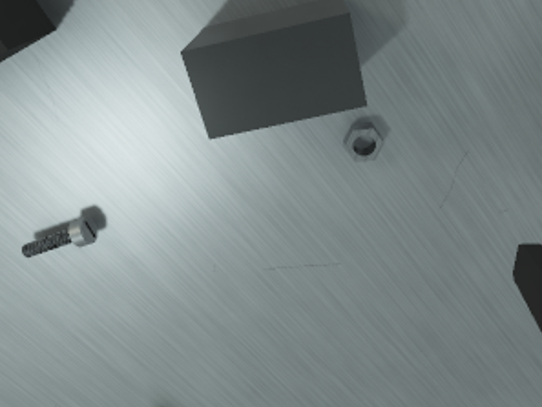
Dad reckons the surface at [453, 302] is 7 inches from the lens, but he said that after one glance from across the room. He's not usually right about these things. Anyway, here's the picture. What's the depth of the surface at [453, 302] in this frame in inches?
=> 9
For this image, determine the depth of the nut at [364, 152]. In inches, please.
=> 7
